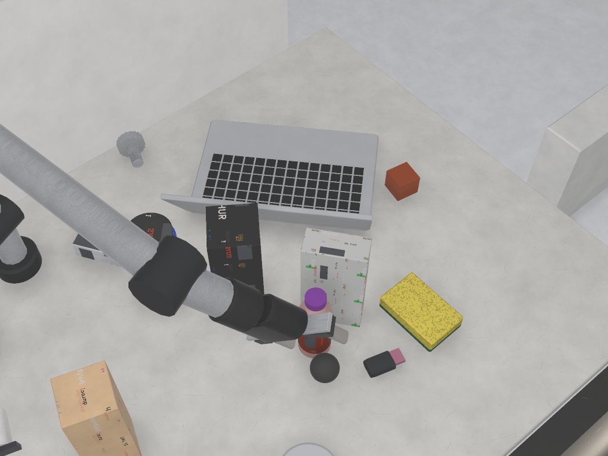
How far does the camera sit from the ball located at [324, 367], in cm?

110.7

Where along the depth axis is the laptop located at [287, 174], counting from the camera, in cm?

134.6

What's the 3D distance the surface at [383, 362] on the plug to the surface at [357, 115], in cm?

50.3

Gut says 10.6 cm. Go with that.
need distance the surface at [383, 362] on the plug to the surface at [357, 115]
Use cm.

50.3

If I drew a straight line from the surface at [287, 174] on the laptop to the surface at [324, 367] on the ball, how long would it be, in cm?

37.9

